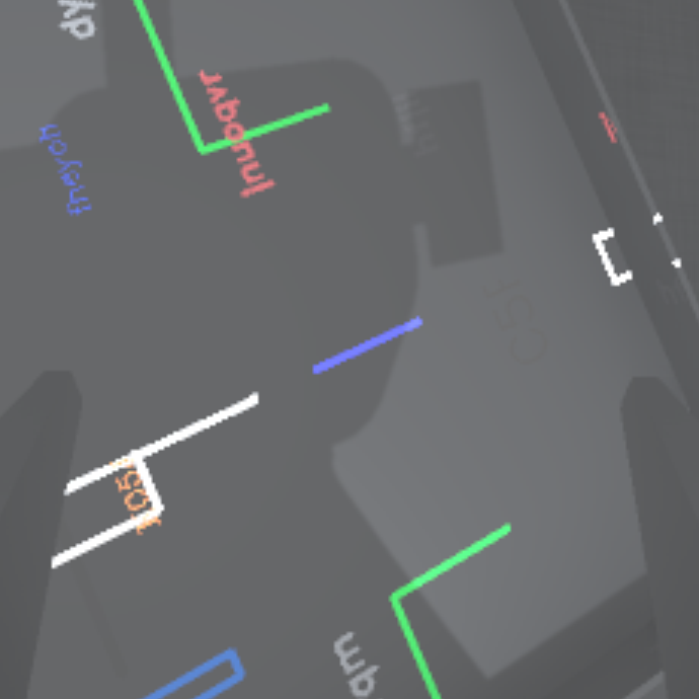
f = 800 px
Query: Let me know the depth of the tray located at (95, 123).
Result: 7.3 inches
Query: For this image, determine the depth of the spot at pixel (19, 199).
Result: 7.1 inches
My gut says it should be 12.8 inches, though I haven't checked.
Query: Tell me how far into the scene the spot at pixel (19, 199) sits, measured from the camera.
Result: 7.1 inches
